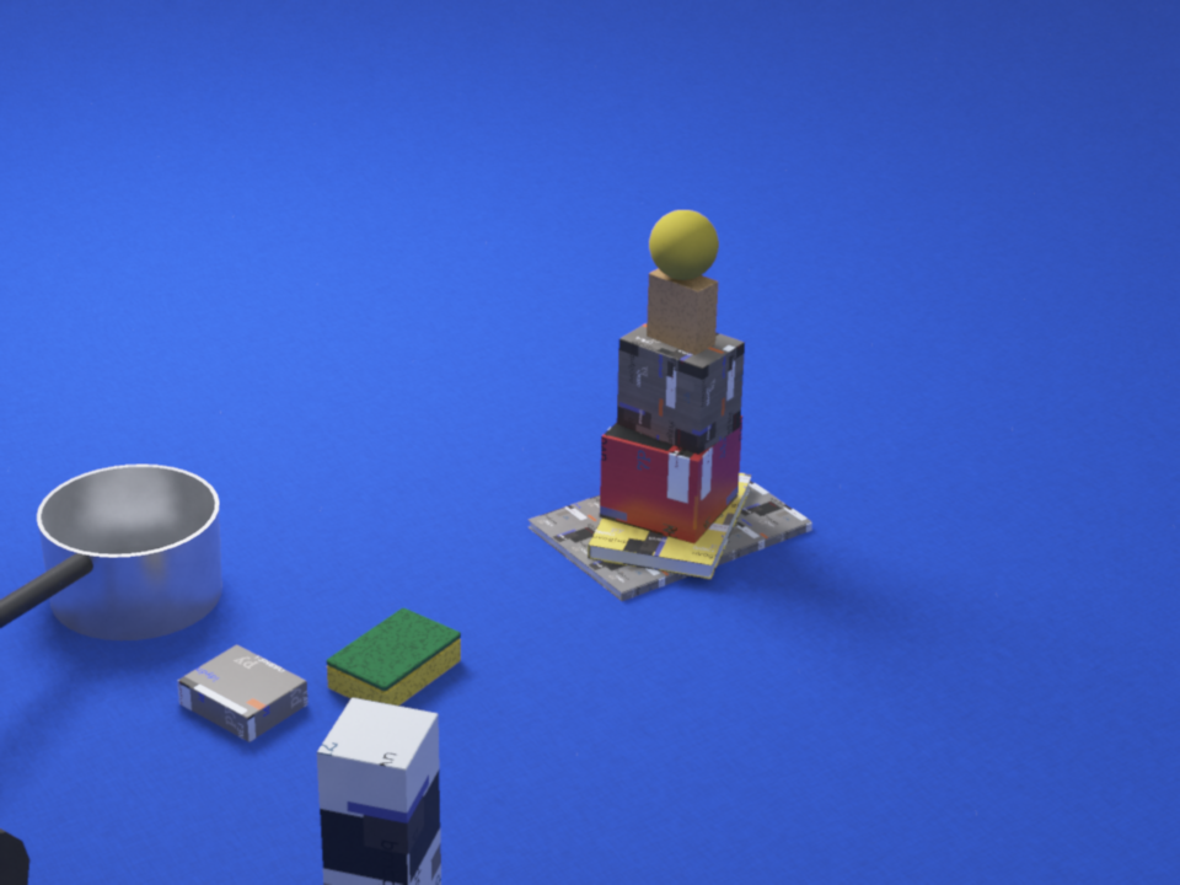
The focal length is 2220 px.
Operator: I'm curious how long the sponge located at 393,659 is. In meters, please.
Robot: Roughly 0.12 metres at its longest.
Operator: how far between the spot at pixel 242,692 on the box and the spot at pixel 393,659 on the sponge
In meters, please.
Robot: It's about 0.14 metres.
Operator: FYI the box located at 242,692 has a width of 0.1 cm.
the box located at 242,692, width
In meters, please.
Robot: 0.1 cm can't be right. It looks like about 0.1 metres.
